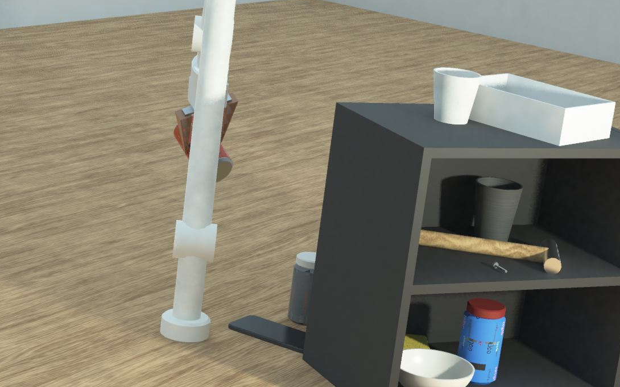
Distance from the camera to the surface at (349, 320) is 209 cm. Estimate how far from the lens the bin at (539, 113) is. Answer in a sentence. The distance between the lens and the bin at (539, 113) is 205 cm.
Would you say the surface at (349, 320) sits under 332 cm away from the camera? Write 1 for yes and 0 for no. 1
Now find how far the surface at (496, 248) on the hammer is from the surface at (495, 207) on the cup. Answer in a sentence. The 3D distance between the surface at (495, 207) on the cup and the surface at (496, 248) on the hammer comes to 6 cm.
